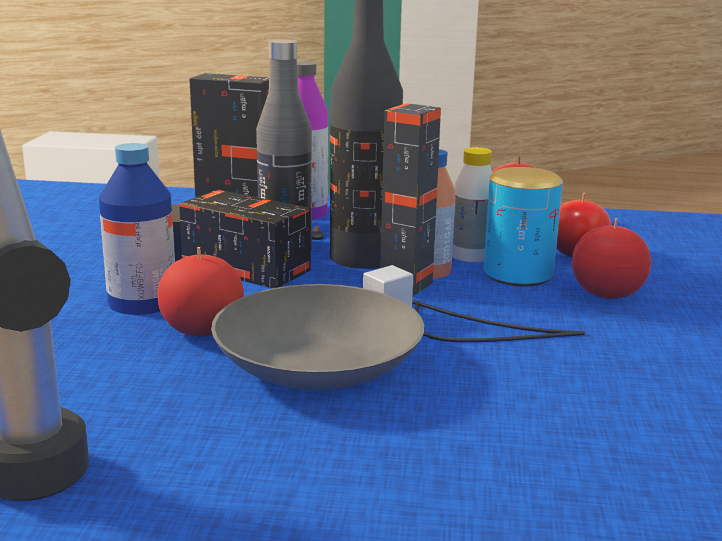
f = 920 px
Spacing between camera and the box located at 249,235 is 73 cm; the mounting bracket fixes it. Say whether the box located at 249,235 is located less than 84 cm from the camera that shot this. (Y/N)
Y
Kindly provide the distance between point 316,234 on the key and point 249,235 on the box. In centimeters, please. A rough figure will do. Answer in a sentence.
Taking depth into account, point 316,234 on the key and point 249,235 on the box are 13 cm apart.
